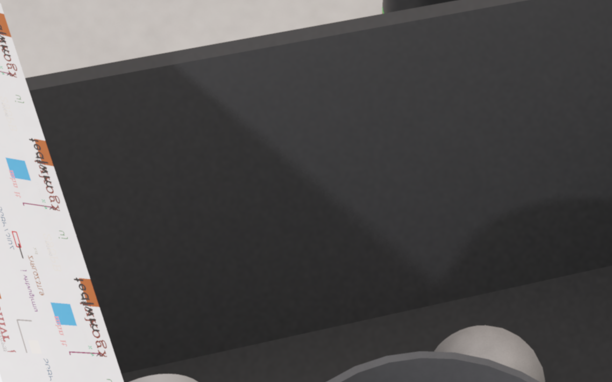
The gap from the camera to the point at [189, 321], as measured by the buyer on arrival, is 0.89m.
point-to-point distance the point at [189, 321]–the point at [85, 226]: 0.1m
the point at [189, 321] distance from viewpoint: 0.89m
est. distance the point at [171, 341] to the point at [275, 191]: 0.12m
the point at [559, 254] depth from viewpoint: 0.94m
